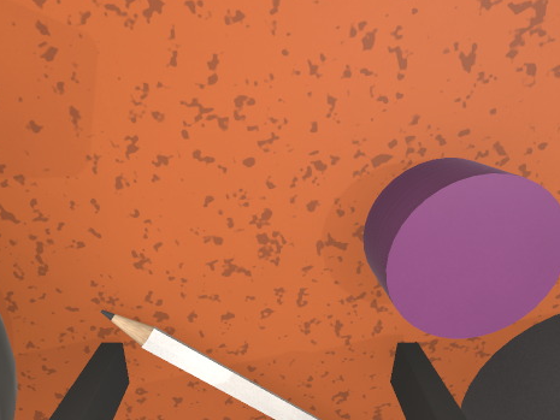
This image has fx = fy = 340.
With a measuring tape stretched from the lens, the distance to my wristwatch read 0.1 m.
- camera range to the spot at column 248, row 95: 0.09 m
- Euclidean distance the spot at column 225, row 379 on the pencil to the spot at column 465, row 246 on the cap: 0.08 m
